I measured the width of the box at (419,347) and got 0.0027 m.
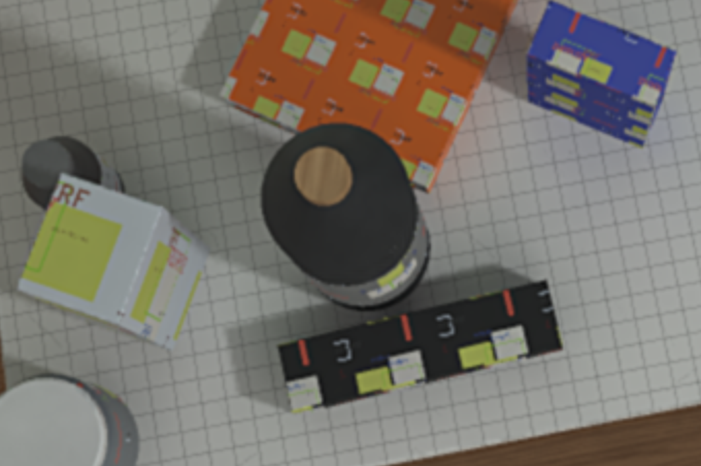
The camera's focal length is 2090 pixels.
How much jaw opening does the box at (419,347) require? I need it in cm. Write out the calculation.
0.0027 m can't be right, so I'll go by the picture.
Depth ≈ 139.7 cm
Opposite edges: (411, 312), (428, 382)
Apparent span = √((428 - 411)² + (382 - 312)²) = 72 px
Physical span = depth × apparent span / focal length = 139.7 × 72 / 2090 = 4.8 cm
